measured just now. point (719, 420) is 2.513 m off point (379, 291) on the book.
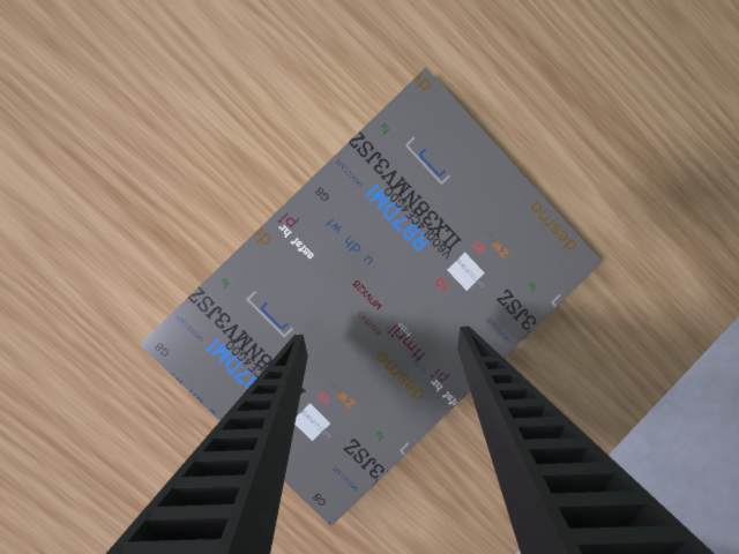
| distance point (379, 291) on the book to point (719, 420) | 2.513 m |
